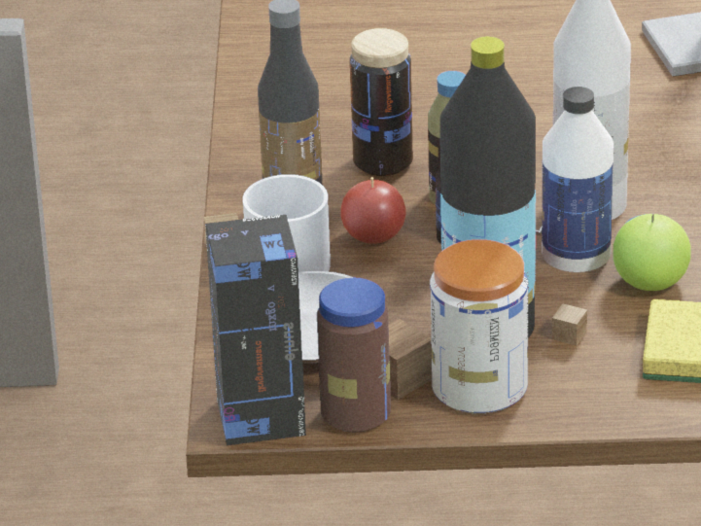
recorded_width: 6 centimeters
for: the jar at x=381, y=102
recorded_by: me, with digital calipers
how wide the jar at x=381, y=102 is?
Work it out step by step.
Physical size = 6.0 cm (from the question)
Answer: 6.0 cm
